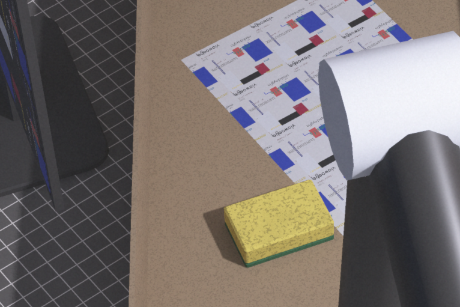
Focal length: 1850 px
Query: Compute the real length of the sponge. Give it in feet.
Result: about 0.3 ft
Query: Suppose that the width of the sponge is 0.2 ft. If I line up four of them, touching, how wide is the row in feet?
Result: 0.8 ft
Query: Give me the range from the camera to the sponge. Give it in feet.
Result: about 5.6 ft
